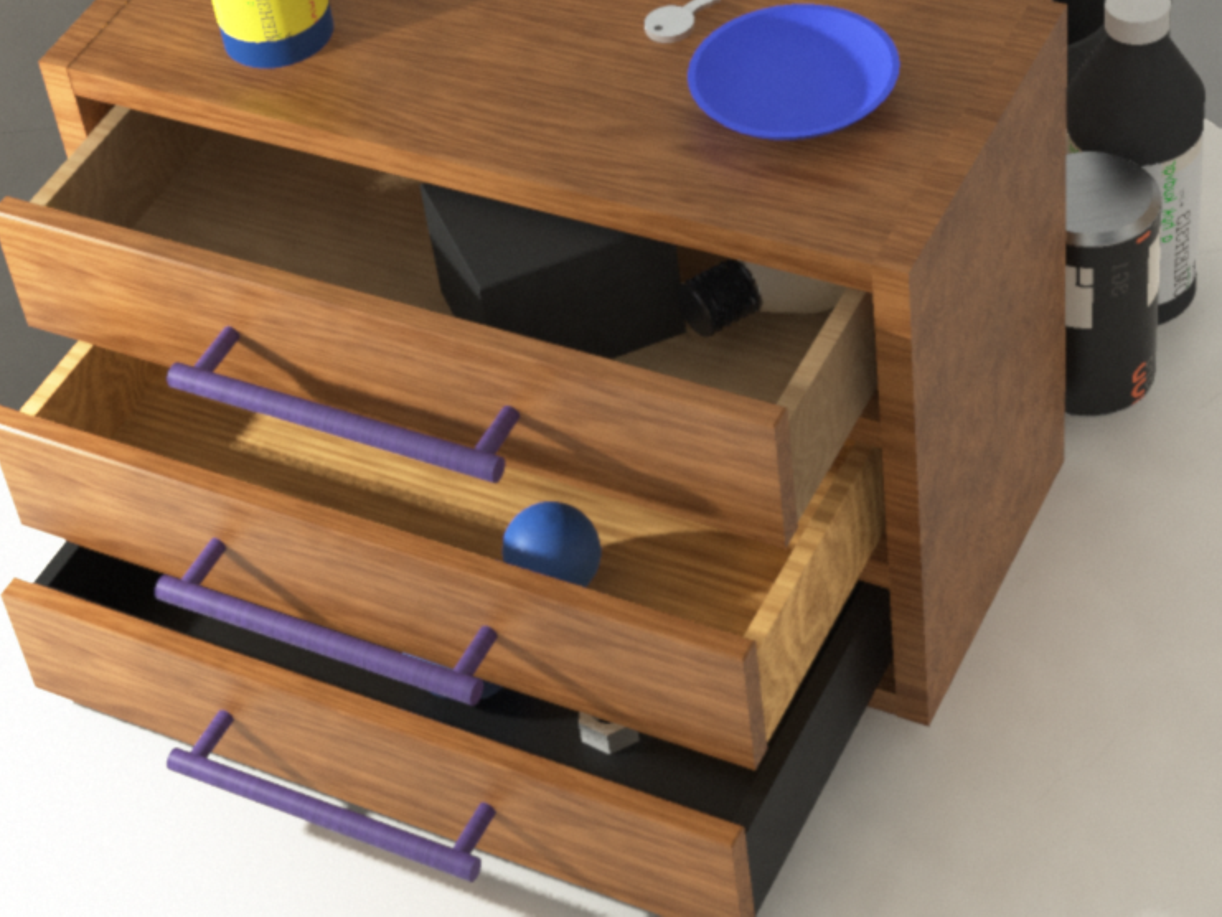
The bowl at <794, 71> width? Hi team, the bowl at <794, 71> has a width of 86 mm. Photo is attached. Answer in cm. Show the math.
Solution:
Real size = 8.6 cm (from the question)
Answer: 8.6 cm
